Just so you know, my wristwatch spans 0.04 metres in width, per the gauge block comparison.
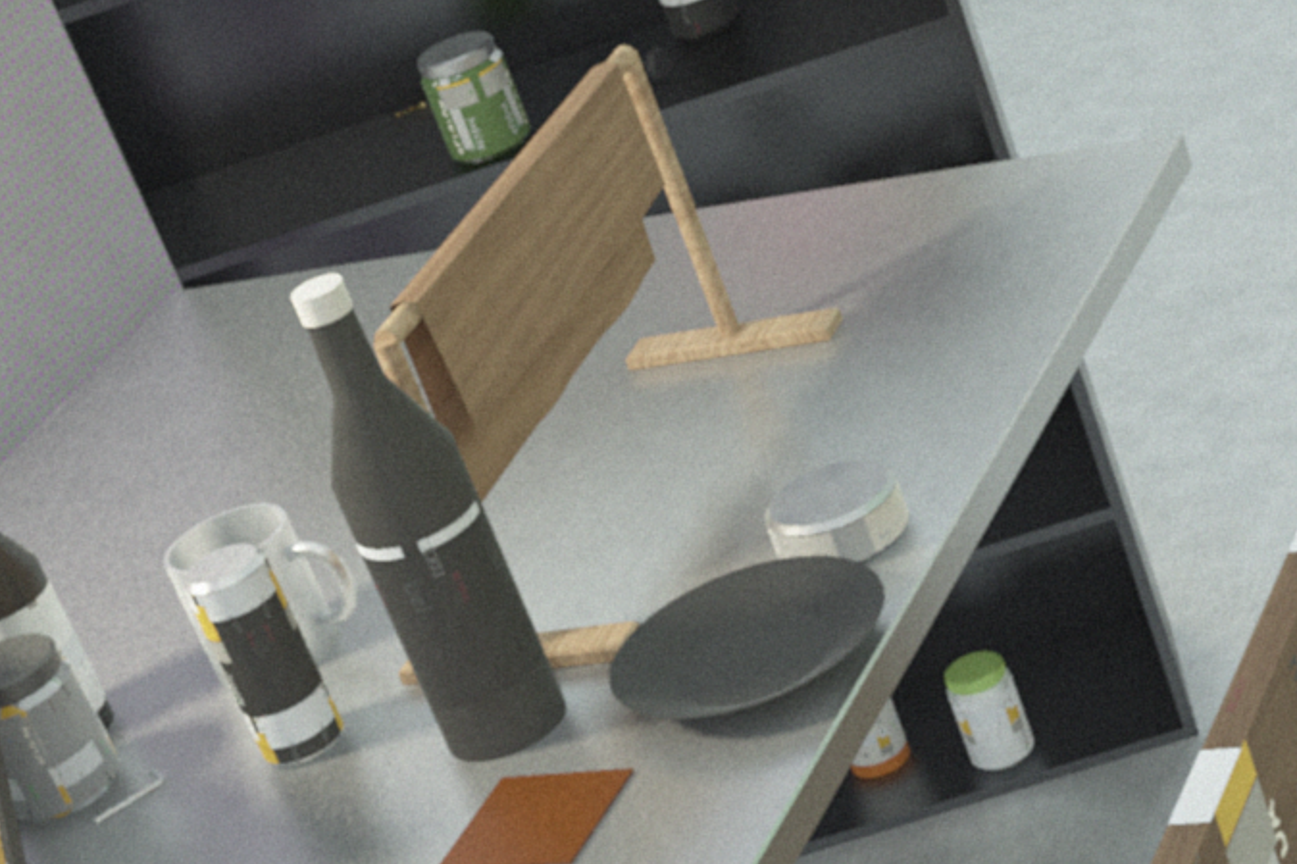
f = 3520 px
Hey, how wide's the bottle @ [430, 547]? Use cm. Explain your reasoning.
Depth ≈ 202.1 cm
Edge pixels: (356, 541), (476, 489)
Apparent size = √((476 − 356)² + (541 − 489)²) = 131 px
Physical size = depth × apparent size ÷ focal length = 202.1 × 131 ÷ 3520 = 7.5 cm
